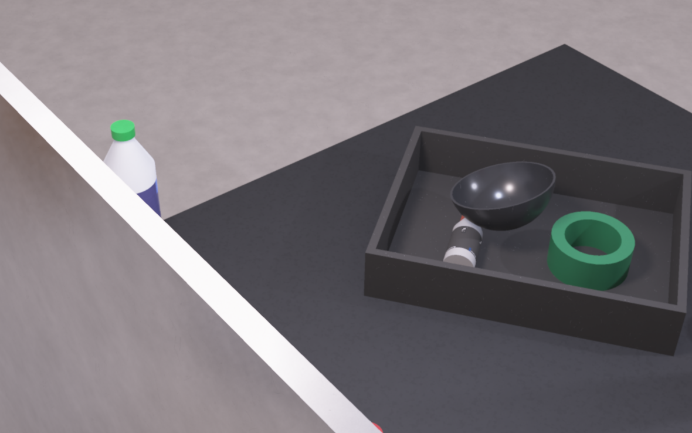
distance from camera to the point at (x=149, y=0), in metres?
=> About 3.9 metres.
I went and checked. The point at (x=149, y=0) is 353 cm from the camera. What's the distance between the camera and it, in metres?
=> 3.53 metres.
